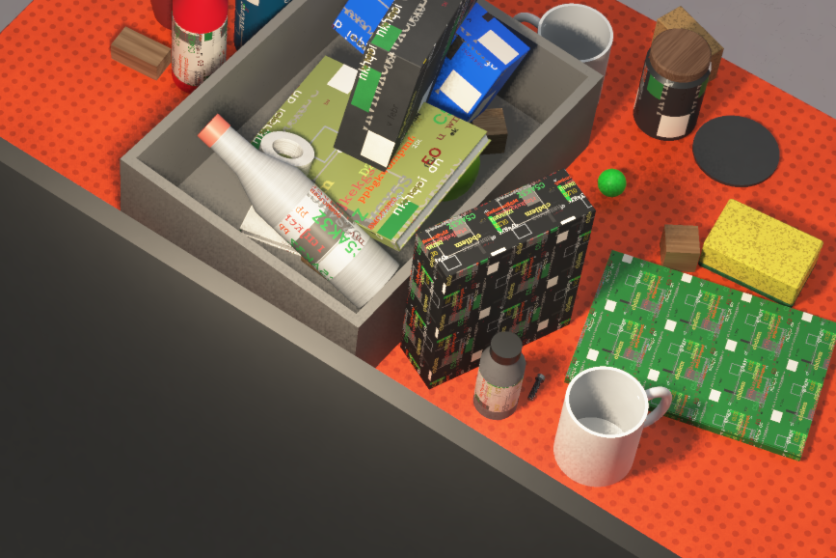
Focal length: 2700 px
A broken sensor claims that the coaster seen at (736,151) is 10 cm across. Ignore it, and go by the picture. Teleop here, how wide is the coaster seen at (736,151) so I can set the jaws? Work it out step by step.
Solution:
Distance from the camera ≈ 283.0 cm
Opposite edges: (697, 132), (774, 170)
Size in the image = √((774 - 697)² + (170 - 132)²) = 86 px
True size = distance from the camera × size in the image / focal length = 283.0 × 86 / 2700 = 9.0 cm
